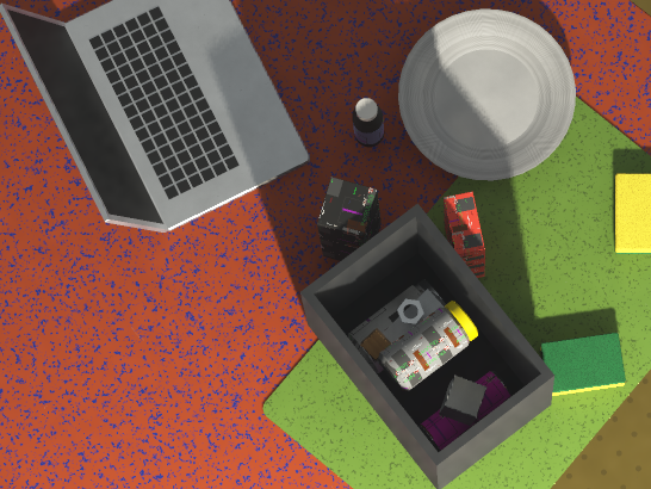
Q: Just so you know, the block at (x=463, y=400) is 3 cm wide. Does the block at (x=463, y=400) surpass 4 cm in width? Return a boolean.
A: false
